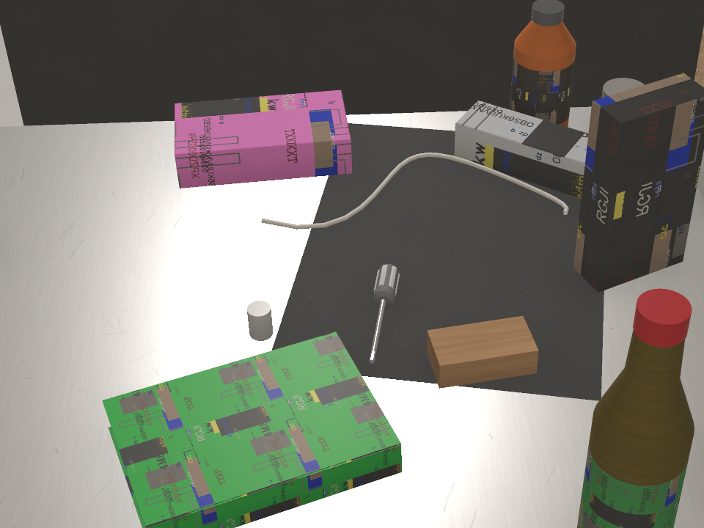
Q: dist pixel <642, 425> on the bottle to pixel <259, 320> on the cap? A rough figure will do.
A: 37 cm
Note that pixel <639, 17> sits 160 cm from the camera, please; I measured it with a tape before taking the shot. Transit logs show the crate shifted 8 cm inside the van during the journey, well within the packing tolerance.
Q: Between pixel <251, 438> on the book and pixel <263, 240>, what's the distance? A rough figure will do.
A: 28 cm
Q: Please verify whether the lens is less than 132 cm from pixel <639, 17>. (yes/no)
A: no
